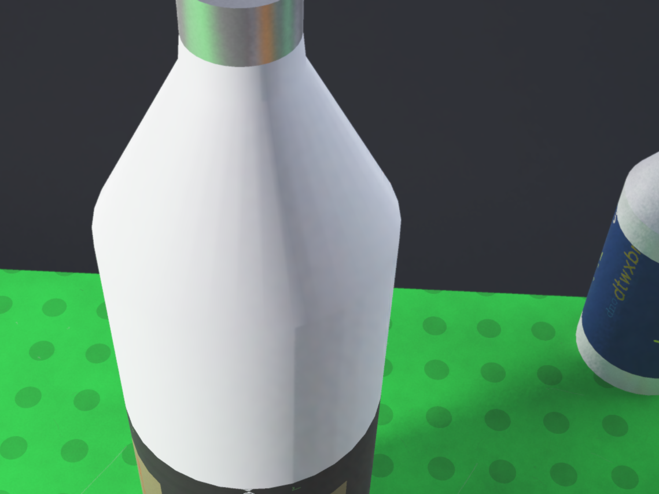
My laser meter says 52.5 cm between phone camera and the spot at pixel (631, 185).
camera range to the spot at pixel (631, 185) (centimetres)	52.5
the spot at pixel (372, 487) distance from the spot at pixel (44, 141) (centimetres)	150.6
